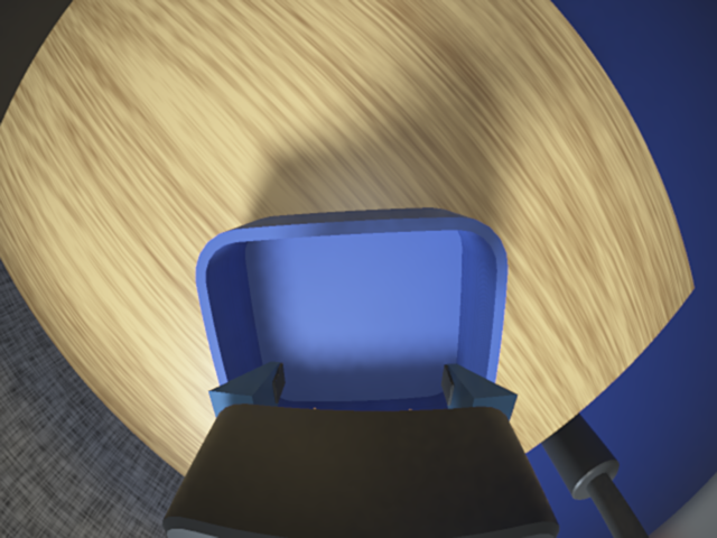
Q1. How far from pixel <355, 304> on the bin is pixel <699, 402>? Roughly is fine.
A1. Approximately 2.61 metres

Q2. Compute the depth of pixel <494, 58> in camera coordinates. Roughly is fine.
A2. Approximately 0.23 metres

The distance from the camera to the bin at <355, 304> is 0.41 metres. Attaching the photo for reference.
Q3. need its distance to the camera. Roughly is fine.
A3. 0.41 metres

